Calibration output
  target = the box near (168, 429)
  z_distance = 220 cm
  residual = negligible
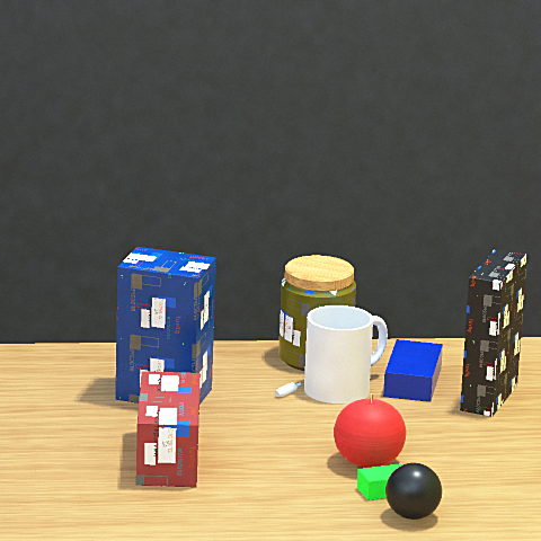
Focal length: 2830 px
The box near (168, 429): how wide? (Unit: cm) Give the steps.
Depth = 220.0 cm (from the question)
Opposite edges: (138, 428), (198, 430)
Size in the image = √((198 - 138)² + (430 - 428)²) = 60 px
True size = depth · size in the image / focal length = 220.0 · 60 / 2830 = 4.7 cm
